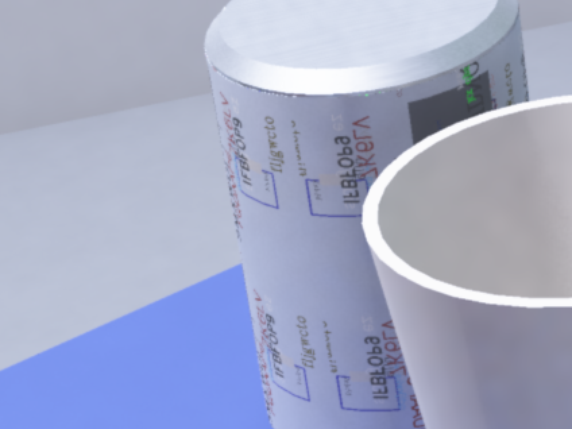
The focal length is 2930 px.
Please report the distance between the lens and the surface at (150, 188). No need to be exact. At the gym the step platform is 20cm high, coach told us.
420cm
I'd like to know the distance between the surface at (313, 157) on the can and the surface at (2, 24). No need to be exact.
372cm
